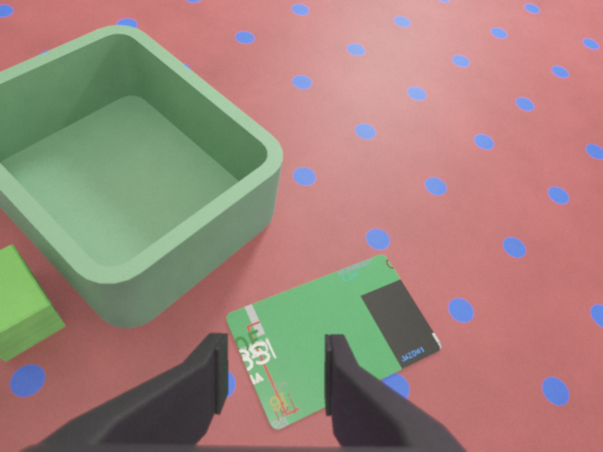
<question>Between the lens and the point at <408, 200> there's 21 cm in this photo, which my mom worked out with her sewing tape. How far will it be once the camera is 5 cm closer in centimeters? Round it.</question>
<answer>16 cm</answer>
